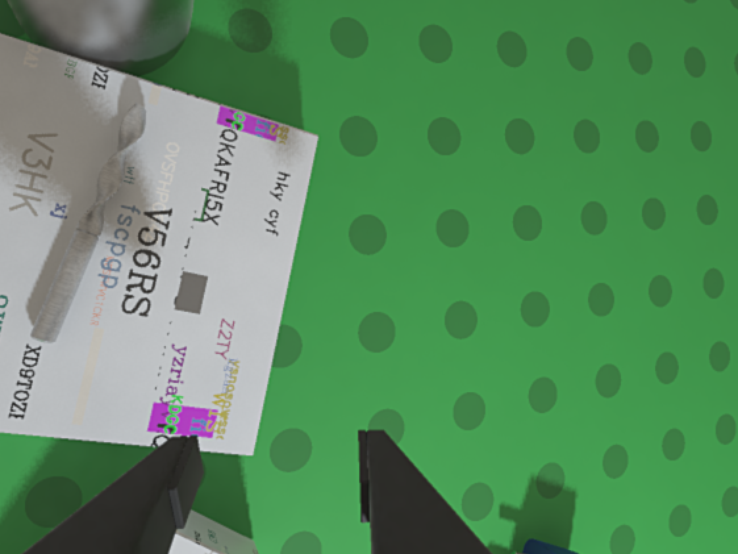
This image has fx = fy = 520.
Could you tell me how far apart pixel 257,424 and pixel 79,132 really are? approximately 123 mm
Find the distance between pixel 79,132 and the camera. approximately 178 mm
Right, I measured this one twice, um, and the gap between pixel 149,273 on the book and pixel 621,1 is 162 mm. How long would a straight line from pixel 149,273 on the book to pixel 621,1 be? 162 mm
